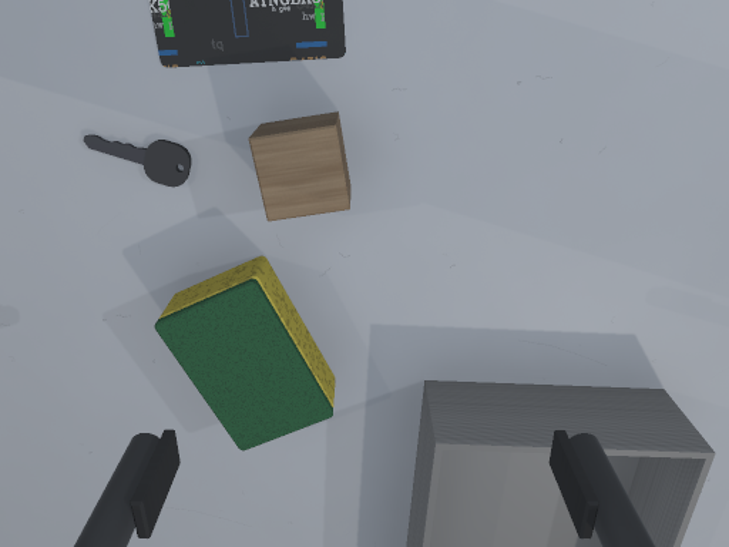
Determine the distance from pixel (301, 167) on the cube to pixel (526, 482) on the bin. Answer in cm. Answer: A straight line from pixel (301, 167) on the cube to pixel (526, 482) on the bin would be 25 centimetres long.
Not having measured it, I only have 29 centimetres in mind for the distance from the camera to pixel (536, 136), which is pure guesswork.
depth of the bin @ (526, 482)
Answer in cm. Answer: Seen from the camera, the bin @ (526, 482) lies at a depth of 37 centimetres.
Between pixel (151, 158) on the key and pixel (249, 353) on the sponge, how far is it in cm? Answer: Pixel (249, 353) on the sponge and pixel (151, 158) on the key are 11 centimetres apart.
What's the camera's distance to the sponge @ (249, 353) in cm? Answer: The sponge @ (249, 353) is at a depth of 29 centimetres.
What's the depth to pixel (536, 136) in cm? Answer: Along the camera's viewing axis, pixel (536, 136) is 28 centimetres out.
